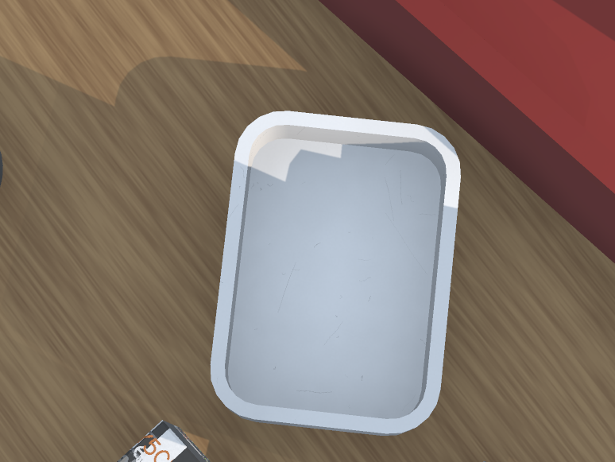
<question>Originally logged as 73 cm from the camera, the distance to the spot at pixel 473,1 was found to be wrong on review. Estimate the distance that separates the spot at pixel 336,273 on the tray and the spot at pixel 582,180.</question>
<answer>Approximately 10.3 cm.</answer>
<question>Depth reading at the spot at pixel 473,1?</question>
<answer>Approximately 61.1 cm.</answer>
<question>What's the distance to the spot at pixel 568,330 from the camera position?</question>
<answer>Approximately 59.5 cm.</answer>
